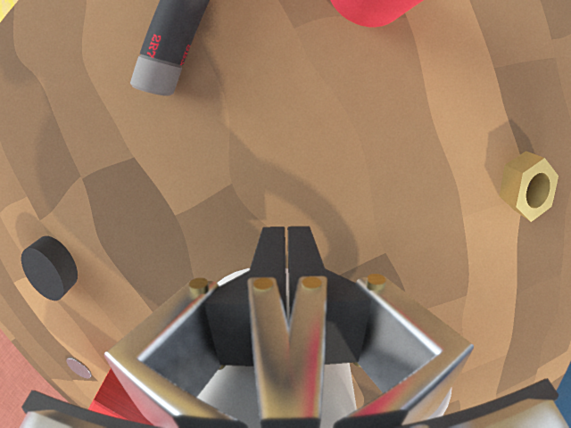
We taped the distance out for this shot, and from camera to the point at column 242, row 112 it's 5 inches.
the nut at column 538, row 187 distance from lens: 5 inches
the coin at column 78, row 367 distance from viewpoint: 8 inches
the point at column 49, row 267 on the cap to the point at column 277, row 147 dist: 6 inches
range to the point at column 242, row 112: 5 inches
